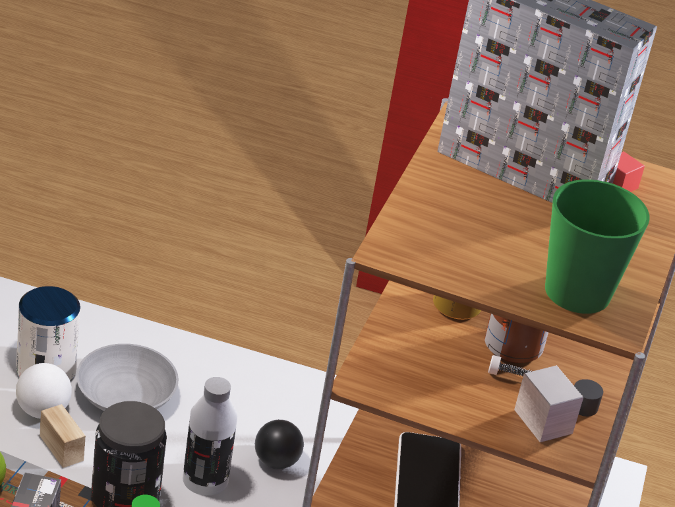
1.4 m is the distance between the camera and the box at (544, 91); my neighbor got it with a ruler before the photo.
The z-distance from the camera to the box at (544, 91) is 1.4 m.
